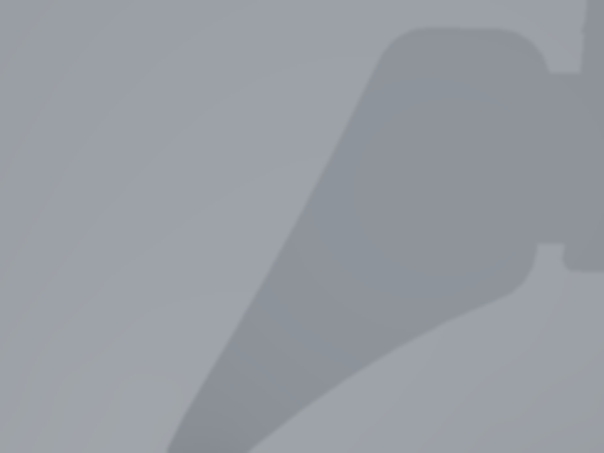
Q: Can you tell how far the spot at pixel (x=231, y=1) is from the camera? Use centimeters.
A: 12.5
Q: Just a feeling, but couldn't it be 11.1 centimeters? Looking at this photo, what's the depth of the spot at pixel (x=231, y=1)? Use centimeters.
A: 12.5
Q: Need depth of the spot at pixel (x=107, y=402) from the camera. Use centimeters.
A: 13.1
